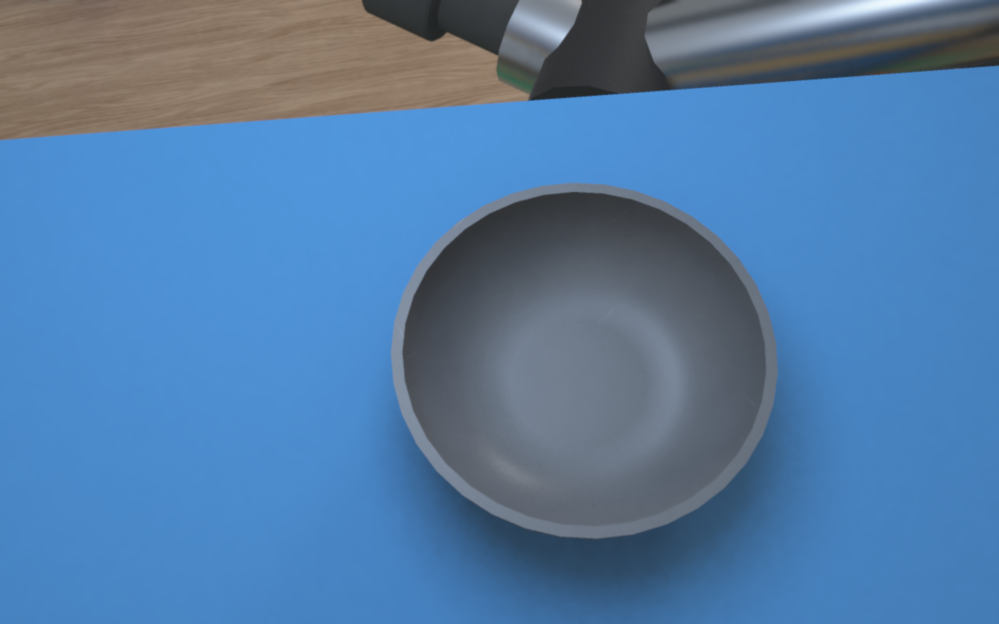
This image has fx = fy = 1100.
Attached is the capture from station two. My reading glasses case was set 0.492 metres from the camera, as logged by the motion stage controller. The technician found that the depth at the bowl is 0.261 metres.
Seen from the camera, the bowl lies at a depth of 0.261 metres.
